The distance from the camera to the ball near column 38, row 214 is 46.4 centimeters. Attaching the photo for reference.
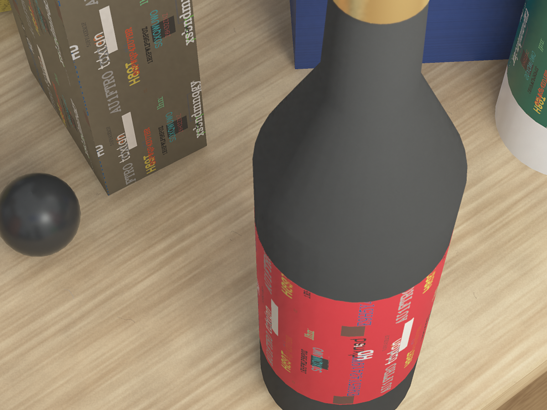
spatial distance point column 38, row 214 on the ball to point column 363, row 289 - 17.3 centimeters
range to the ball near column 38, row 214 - 46.4 centimeters
